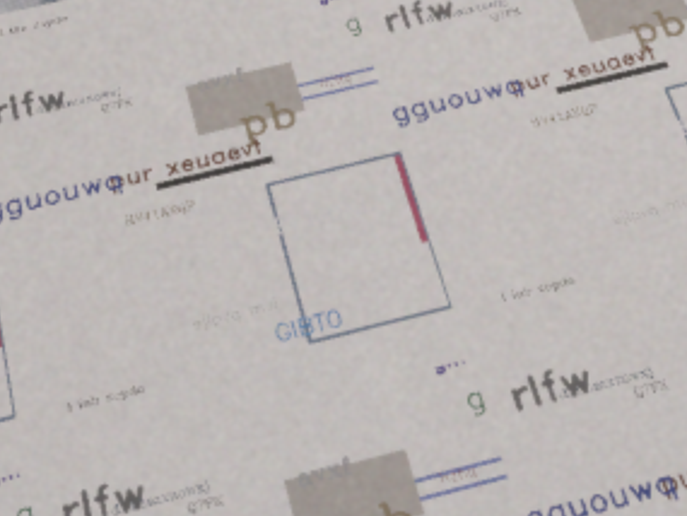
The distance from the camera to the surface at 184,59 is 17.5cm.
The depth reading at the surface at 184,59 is 17.5cm.
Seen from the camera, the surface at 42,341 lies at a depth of 15.6cm.
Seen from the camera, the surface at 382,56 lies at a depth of 17.6cm.
